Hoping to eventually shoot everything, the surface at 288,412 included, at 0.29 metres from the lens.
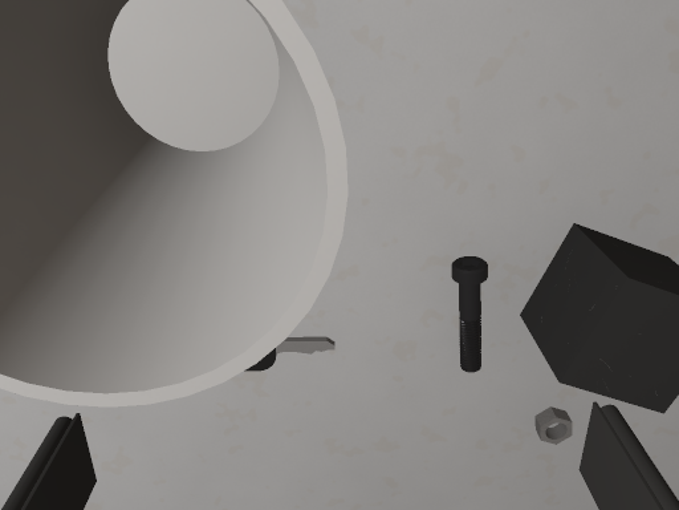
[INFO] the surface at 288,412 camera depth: 0.24 metres
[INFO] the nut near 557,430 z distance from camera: 0.25 metres
